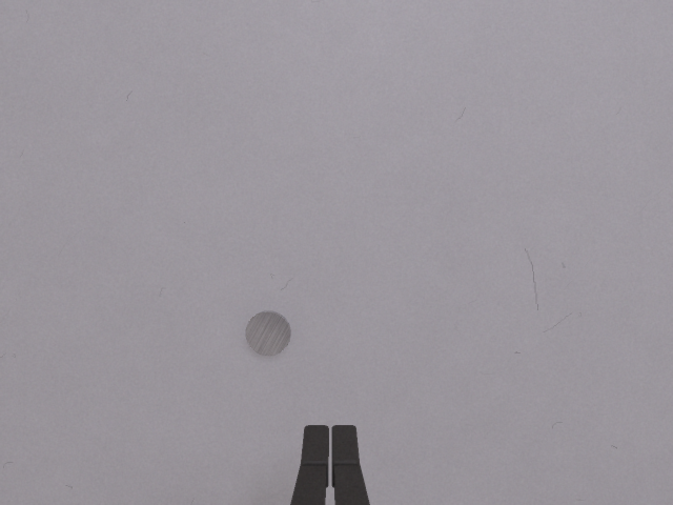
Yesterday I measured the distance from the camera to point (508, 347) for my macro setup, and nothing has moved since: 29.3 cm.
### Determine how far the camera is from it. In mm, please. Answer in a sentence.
The distance between the lens and point (508, 347) is 293 mm.

